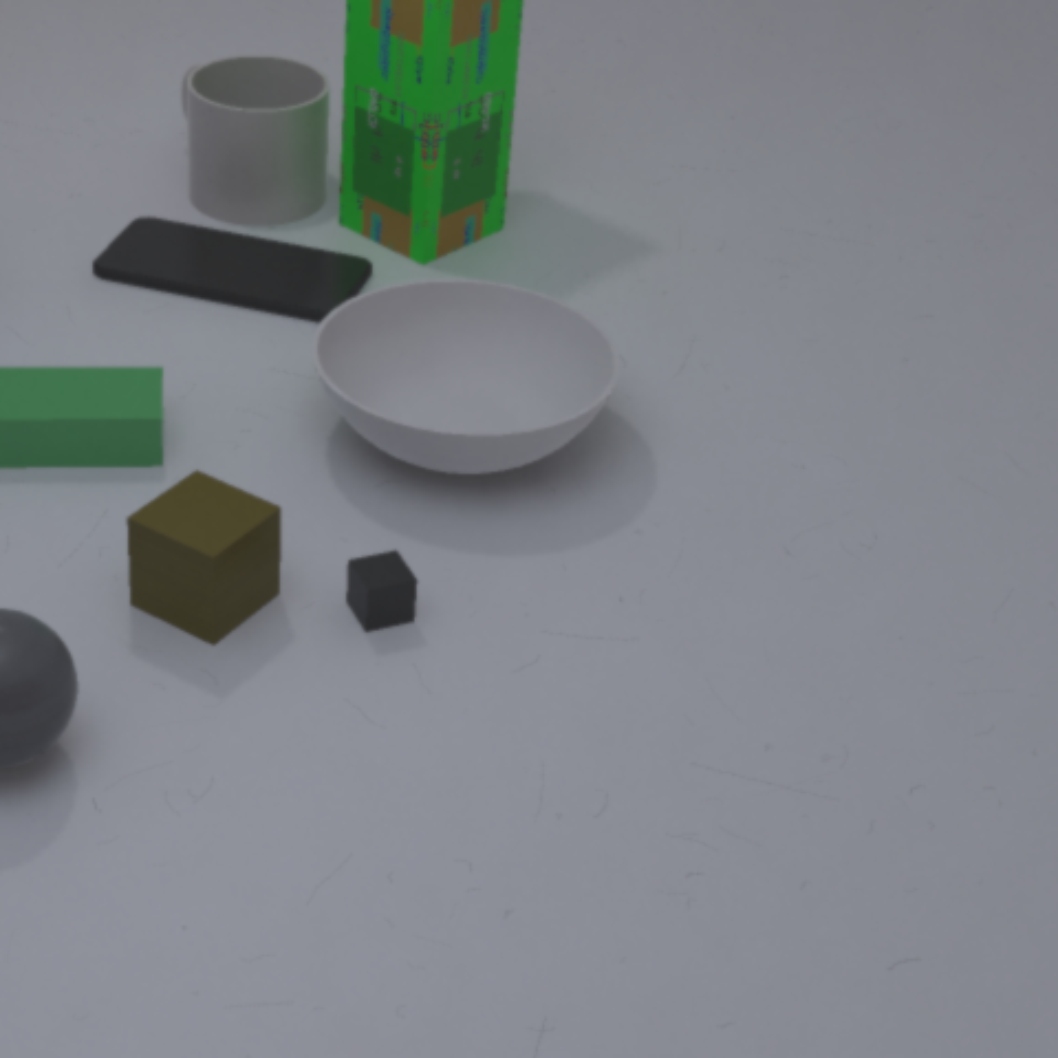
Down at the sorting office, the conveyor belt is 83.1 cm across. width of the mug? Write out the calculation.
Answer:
Depth ≈ 126.0 cm
Endpoints: (188, 141), (327, 141)
Span in the image = 327 − 188 = 139 px
Focal length ≈ 2010 px
Real span = depth × span in the image ÷ focal length = 126.0 × 139 ÷ 2010 = 8.7 cm
